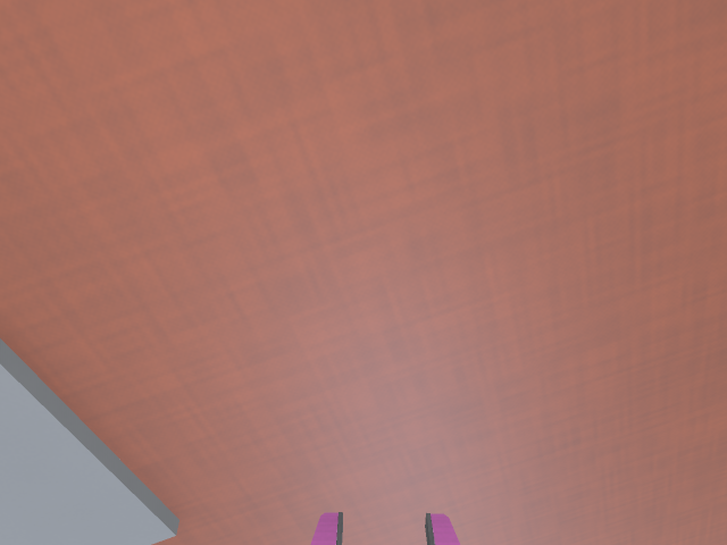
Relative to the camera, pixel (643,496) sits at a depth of 0.14 m.
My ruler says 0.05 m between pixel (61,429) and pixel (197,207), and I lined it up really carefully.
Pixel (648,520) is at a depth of 0.13 m.
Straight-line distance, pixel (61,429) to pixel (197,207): 0.05 m.
